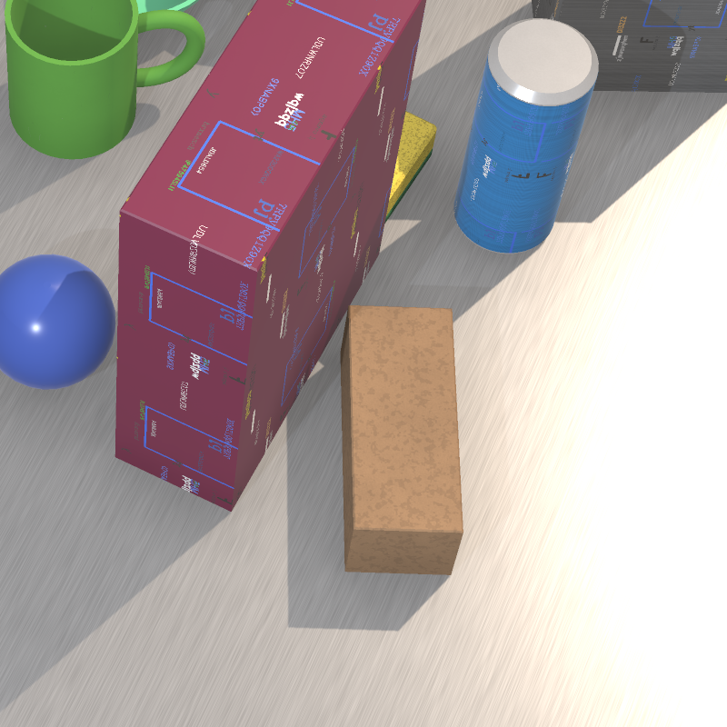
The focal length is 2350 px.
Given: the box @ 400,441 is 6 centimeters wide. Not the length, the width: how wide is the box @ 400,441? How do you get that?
Actual size = 6.0 cm (from the question)
There's nothing to calculate: the width is 6.0 cm.
